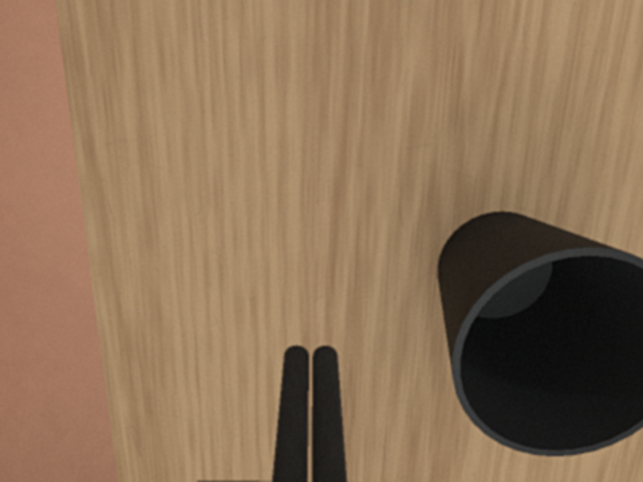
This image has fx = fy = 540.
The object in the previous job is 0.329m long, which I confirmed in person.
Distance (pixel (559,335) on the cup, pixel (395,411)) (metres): 0.107
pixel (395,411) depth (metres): 0.325
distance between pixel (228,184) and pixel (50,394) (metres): 0.171
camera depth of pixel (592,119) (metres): 0.269
